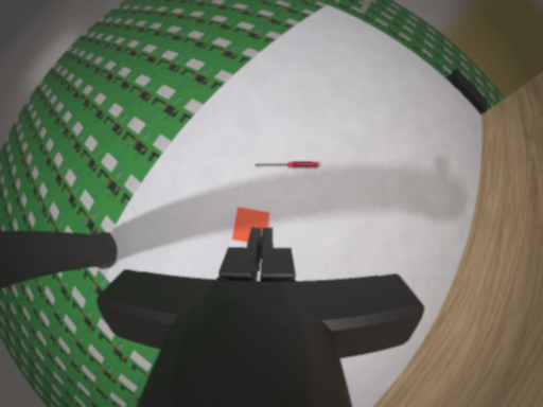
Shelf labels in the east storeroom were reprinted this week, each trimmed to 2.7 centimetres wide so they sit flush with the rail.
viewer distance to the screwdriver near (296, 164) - 43.3 centimetres
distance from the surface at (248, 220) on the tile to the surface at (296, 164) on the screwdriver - 15.2 centimetres
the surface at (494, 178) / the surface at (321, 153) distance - 60.2 centimetres
